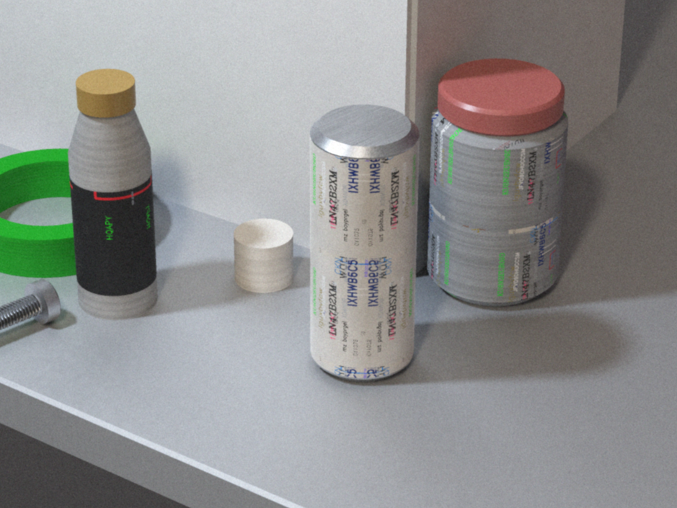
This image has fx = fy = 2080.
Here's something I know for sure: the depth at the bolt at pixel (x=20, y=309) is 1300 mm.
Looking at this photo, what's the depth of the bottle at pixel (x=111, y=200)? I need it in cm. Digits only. 127.7
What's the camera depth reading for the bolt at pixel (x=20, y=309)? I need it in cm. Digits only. 130
